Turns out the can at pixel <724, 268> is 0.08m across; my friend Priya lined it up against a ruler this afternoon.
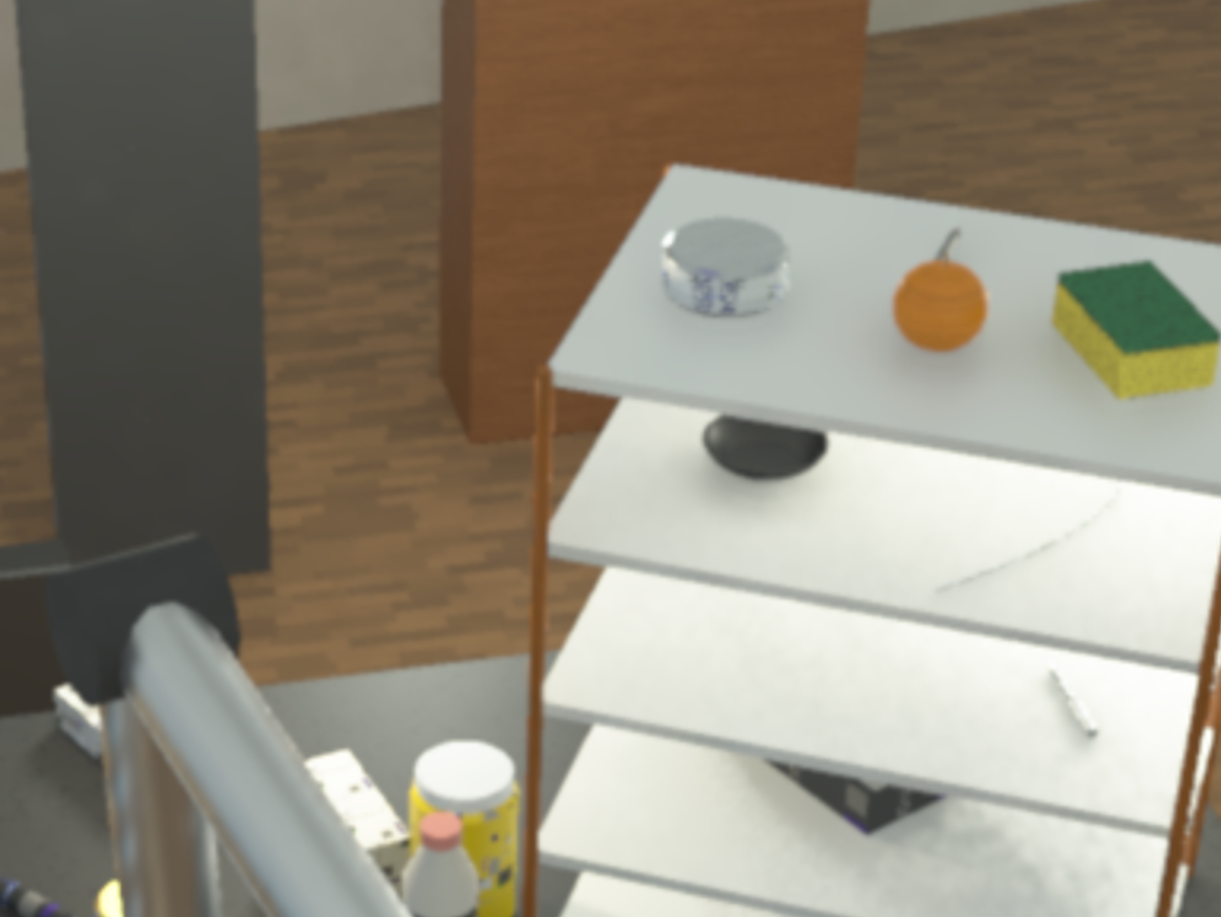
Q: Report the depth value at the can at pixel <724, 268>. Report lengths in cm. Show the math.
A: Physical size: about 8.0 cm (your figure)
Endpoints: (664, 268), (788, 268)
Size in the image = 788 - 664 = 124 px
Focal length: about 3200 px
Depth = focal length * physical size / size in the image = 3200 * 8.0 / 124 = 206.5 cm
